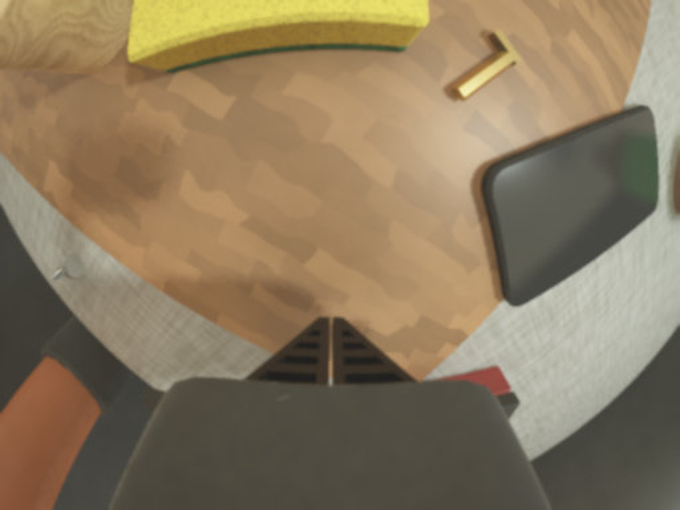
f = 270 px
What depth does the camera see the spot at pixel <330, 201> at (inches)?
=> 4
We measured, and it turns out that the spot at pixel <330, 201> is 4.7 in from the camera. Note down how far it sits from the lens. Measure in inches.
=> 4.7
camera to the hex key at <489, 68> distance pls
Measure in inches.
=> 3.4
